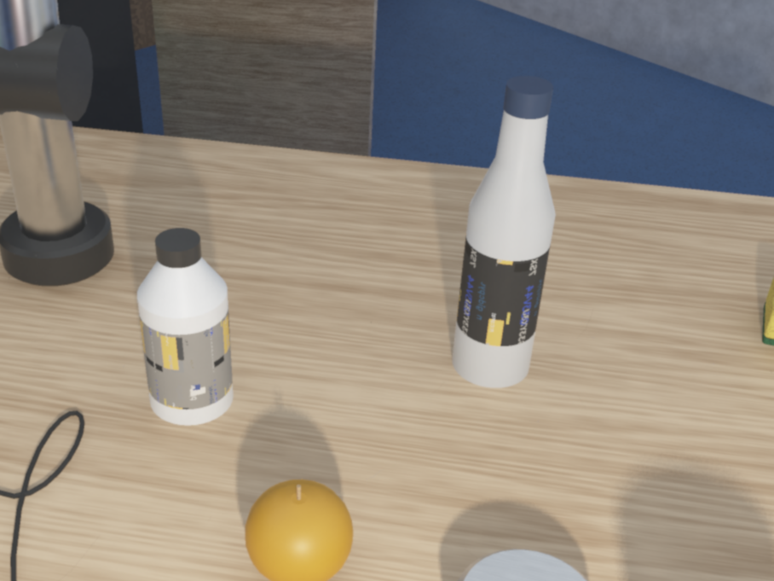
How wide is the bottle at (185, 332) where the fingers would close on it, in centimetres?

For the bottle at (185, 332), the width is 6 cm.

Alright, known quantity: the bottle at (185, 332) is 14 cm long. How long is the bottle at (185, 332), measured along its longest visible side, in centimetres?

The span of the bottle at (185, 332) along its longest direction is 14 cm.

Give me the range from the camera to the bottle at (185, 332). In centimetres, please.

Relative to the camera, the bottle at (185, 332) sits at a depth of 65.3 cm.

